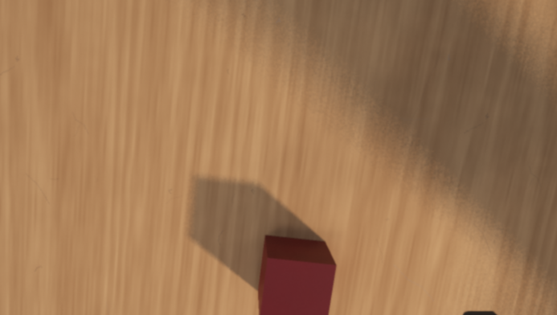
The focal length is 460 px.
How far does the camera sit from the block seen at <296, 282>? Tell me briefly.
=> Looks like 0.212 m.
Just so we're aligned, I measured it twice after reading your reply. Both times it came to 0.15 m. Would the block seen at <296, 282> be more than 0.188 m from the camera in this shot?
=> nope
